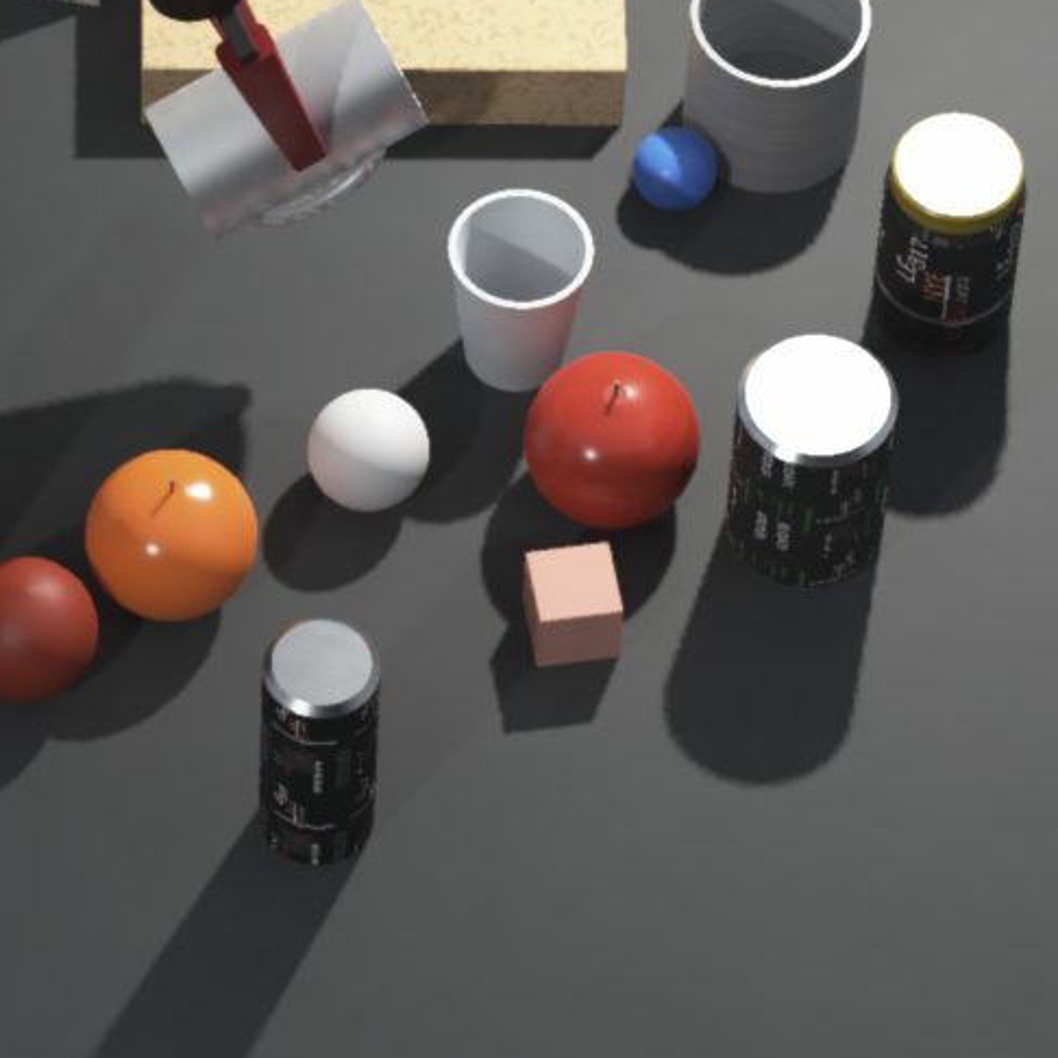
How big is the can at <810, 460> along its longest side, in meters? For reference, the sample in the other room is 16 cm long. 0.12 meters.
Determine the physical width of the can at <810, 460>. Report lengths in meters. 0.07 meters.
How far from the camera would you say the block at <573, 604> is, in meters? 4.53 meters.
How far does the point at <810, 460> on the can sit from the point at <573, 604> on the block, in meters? 0.13 meters.
